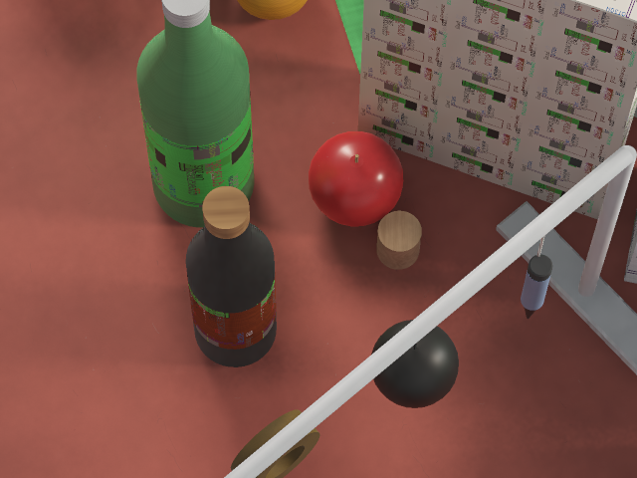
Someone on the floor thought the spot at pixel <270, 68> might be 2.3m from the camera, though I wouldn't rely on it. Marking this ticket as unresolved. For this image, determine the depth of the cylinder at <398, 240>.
approximately 1.79m
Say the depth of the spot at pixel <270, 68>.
approximately 1.88m
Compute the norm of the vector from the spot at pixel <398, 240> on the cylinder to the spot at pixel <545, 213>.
approximately 0.25m
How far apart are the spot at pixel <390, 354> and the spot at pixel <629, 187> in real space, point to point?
approximately 0.39m
